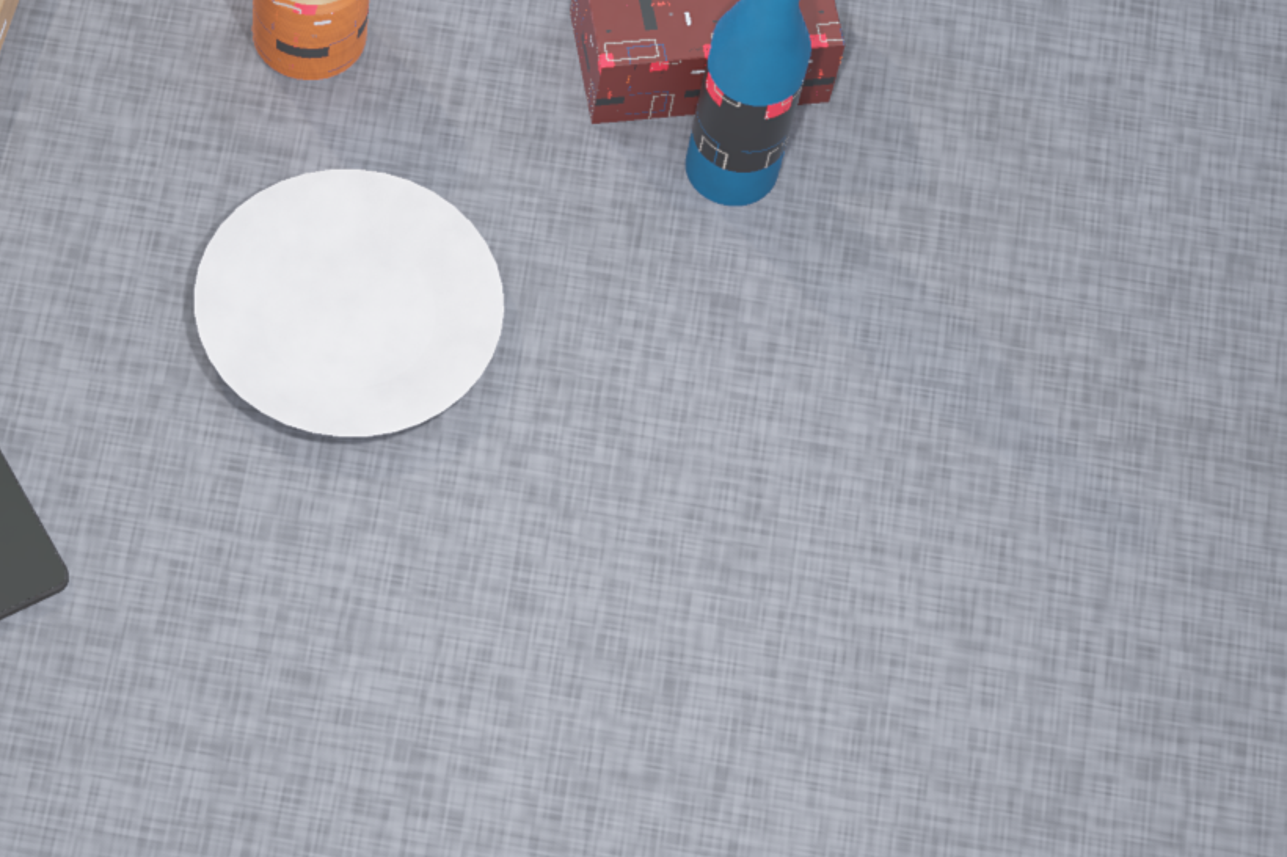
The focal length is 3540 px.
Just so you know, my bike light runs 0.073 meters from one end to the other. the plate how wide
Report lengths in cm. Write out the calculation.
Distance from the camera ~ 218.6 cm
Endpoints: (195, 302), (503, 302)
Apparent size = 503 - 195 = 308 px
Real size = distance from the camera * apparent size / focal length = 218.6 * 308 / 3540 = 19.0 cm
